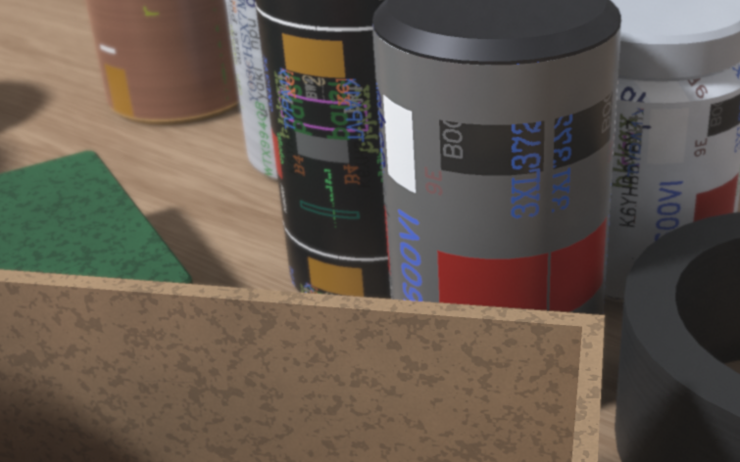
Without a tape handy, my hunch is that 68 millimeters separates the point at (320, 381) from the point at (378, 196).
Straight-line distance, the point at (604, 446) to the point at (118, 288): 144 millimeters.
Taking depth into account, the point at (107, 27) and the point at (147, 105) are 40 millimeters apart.
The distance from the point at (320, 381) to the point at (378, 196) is 91 millimeters.
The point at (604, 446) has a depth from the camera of 287 millimeters.
